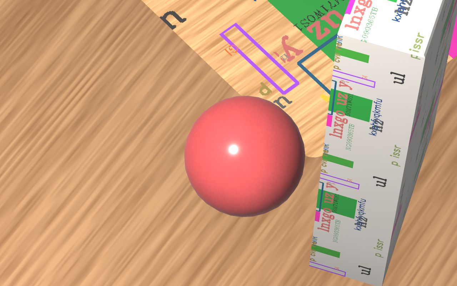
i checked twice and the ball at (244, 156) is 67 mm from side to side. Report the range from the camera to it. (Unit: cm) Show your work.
Real size ~ 6.7 cm (given)
Endpoints: (191, 129), (298, 183)
Apparent size = sqrt((298 - 191)**2 + (183 - 129)**2) = 120 px
Focal length ~ 1990 px
Distance from the camera = focal length * real size / apparent size = 1990 * 6.7 / 120 = 111.1 cm
